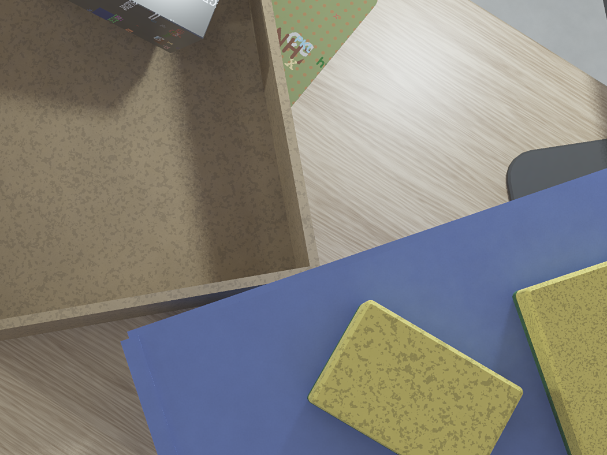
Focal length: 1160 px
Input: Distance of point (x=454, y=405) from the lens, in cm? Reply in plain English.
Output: Depth: 55.2 centimetres.
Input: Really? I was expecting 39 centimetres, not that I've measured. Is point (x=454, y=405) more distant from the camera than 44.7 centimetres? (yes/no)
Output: yes
